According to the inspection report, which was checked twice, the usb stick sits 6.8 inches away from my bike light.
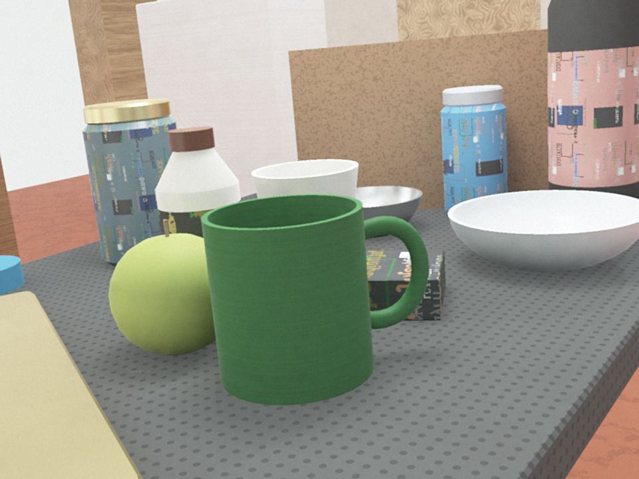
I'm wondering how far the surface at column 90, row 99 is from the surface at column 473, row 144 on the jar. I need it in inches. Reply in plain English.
Straight-line distance, the surface at column 473, row 144 on the jar to the surface at column 90, row 99: 140.1 inches.
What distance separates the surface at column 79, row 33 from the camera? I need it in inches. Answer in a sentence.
Seen from the camera, the surface at column 79, row 33 lies at a depth of 151.2 inches.
